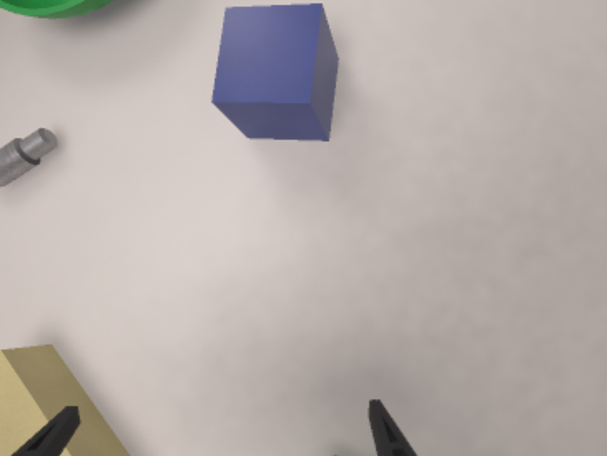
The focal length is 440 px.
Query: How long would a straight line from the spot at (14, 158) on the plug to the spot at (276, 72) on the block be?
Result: 0.133 m
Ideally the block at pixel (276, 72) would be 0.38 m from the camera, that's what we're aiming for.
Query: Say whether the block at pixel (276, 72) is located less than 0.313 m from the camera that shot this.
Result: Yep
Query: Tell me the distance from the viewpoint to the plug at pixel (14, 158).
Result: 0.203 m
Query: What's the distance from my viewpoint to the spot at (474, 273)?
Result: 0.161 m
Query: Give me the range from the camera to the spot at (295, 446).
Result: 0.165 m
